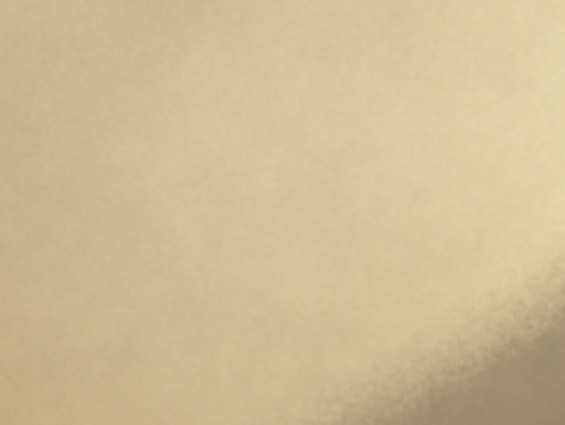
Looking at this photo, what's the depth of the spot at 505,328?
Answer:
6 in.
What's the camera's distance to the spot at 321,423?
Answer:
6.2 in.
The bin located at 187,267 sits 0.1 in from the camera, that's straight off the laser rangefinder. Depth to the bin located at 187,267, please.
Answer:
0.1 in can't be right. It looks like about 5.7 in.
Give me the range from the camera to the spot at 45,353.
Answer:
5.9 in.
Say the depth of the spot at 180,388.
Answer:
6 in.
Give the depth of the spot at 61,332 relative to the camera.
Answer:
5.8 in.
